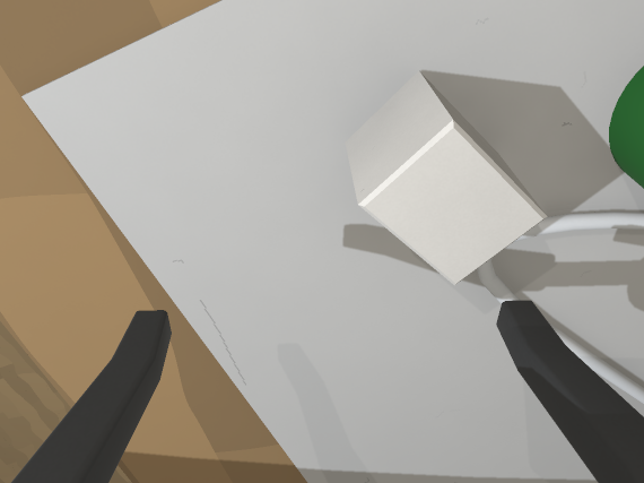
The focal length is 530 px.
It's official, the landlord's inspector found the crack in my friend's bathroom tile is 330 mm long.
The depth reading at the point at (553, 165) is 179 mm.
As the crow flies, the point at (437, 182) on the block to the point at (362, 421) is 154 mm.
